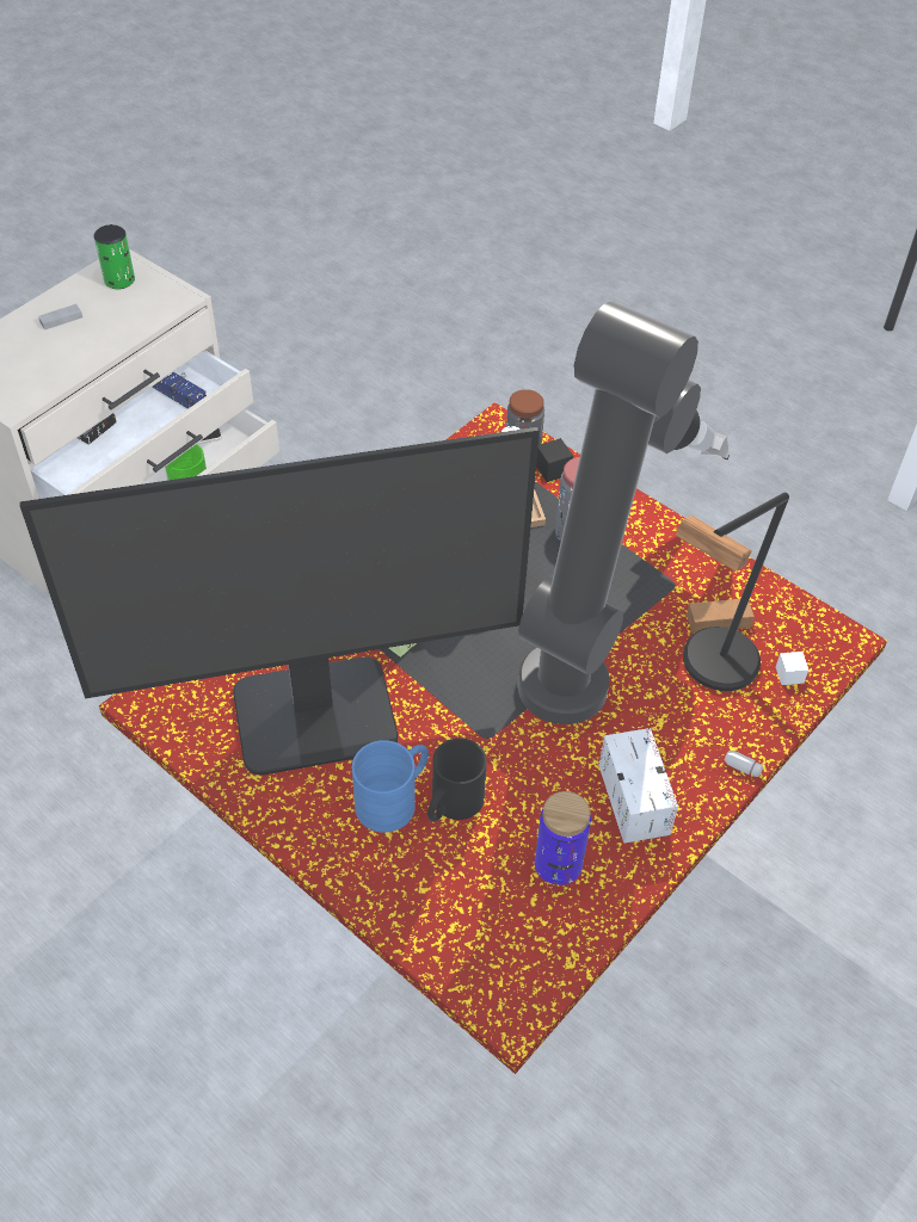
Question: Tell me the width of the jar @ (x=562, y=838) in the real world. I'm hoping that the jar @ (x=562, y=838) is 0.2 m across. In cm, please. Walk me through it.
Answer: Distance from the camera ≈ 168.9 cm
Endpoints: (539, 833), (586, 842)
Apparent size = √((586 - 539)² + (842 - 833)²) = 48 px
Focal length ≈ 1340 px
Physical size = distance from the camera × apparent size / focal length = 168.9 × 48 / 1340 = 6.1 cm
